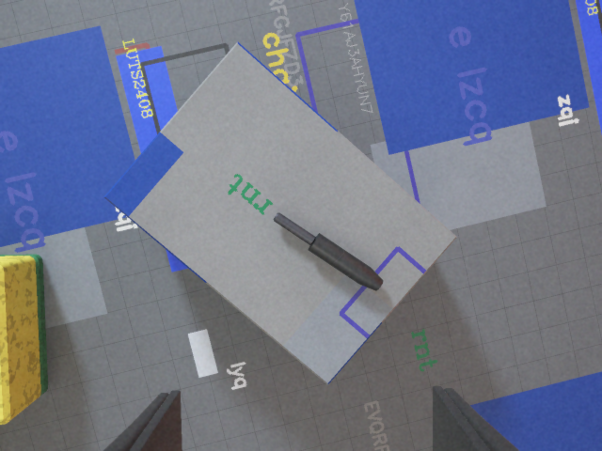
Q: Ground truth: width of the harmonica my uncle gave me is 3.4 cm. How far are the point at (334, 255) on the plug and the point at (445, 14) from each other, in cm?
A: 14.5 cm.
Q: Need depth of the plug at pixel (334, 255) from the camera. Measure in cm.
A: 17.5 cm.
